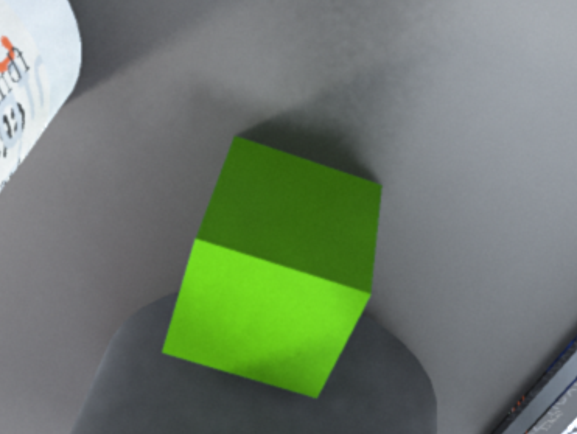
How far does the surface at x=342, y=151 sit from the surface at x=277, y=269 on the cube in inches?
1.3 inches.
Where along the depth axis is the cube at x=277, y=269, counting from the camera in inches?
5.2 inches.
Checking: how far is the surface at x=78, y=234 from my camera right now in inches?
7 inches.
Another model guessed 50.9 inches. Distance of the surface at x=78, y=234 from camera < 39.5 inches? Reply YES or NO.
YES.
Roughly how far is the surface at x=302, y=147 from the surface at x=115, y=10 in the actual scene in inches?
1.6 inches.
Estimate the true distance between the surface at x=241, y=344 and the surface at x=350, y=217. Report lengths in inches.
1.2 inches.
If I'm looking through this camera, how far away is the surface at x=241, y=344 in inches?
5.7 inches.
